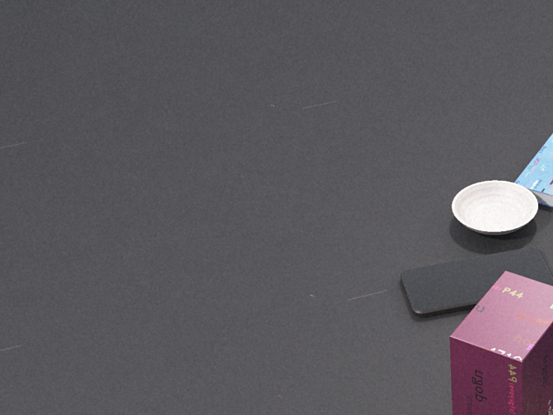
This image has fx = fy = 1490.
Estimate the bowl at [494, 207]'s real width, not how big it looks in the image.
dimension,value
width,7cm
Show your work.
Real span = 7.0 cm (given)
There's nothing to calculate: the width is 7.0 cm.
